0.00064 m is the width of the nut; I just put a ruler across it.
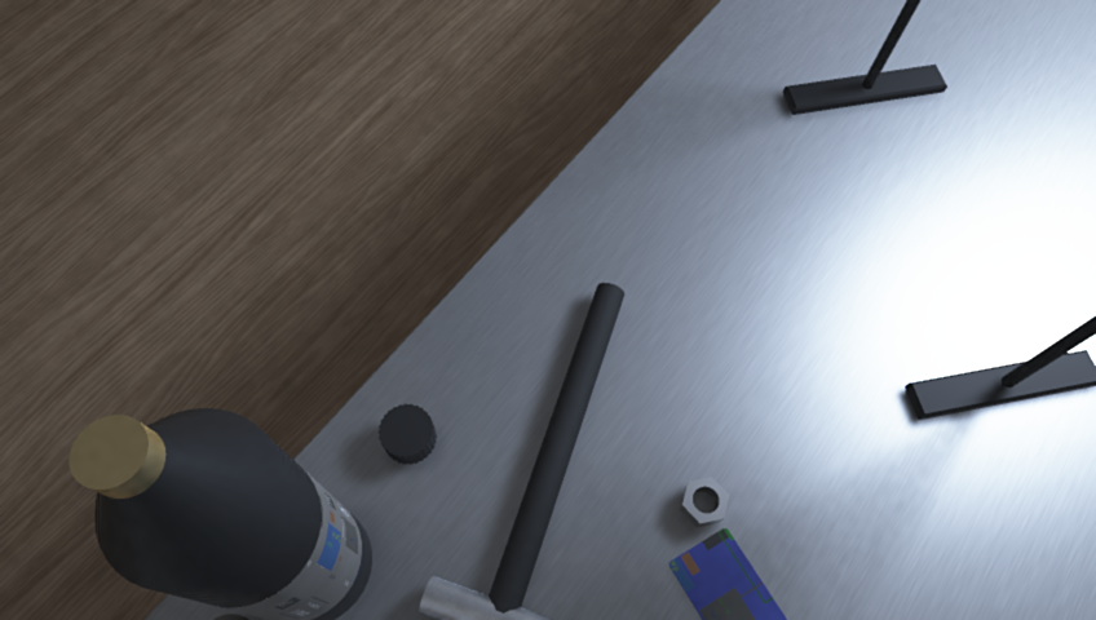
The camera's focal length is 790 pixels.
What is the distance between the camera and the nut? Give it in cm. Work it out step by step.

0.00064 m can't be right, so I'll go by the picture.
Actual size ≈ 3.6 cm
Opposite edges: (686, 484), (721, 519)
Size in the image = √((721 - 686)² + (519 - 484)²) = 49 px
Distance from the camera = focal length · actual size / size in the image = 790 · 3.6 / 49 = 58.0 cm
